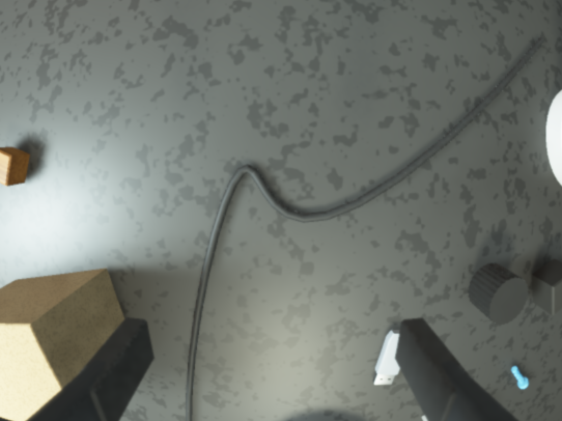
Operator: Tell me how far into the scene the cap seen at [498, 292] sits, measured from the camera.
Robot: 17.7 cm.
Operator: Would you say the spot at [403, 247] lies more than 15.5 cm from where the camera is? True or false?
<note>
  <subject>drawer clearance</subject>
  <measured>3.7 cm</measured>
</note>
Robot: True.
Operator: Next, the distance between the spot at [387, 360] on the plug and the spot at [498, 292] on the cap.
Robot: 9.3 cm.
